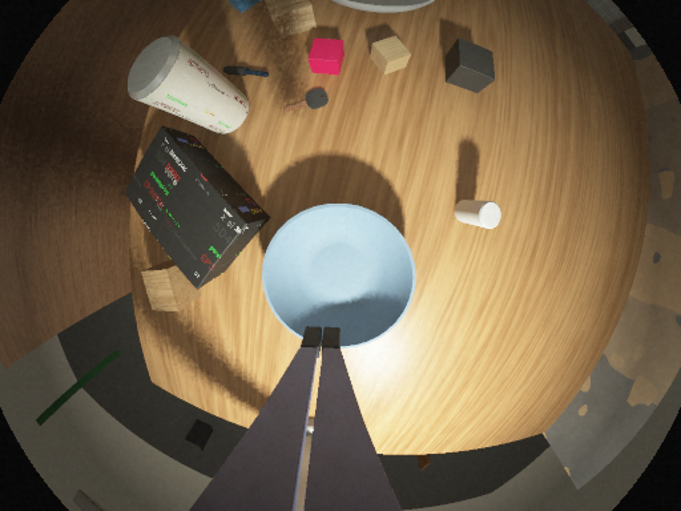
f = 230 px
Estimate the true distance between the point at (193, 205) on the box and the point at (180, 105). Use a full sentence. Taking depth into account, the point at (193, 205) on the box and the point at (180, 105) are 0.088 m apart.
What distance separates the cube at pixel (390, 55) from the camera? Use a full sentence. The distance from the camera to the cube at pixel (390, 55) is 0.163 m.
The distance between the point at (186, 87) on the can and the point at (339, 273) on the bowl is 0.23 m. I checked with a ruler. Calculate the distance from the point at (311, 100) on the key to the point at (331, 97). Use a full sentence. As the crow flies, the point at (311, 100) on the key to the point at (331, 97) is 0.022 m.
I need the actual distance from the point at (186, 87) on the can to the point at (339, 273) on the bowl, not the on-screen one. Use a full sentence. Between the point at (186, 87) on the can and the point at (339, 273) on the bowl, the distance is 0.23 m.
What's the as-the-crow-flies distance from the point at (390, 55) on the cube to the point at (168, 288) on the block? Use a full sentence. As the crow flies, the point at (390, 55) on the cube to the point at (168, 288) on the block is 0.35 m.
